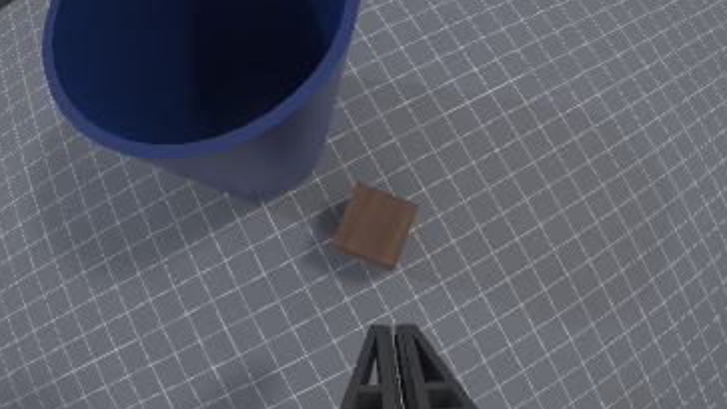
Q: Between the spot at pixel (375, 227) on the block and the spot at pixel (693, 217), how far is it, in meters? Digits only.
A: 0.144
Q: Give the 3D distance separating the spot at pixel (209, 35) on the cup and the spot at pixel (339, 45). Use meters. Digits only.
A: 0.085
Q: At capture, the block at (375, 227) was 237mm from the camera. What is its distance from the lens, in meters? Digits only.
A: 0.237
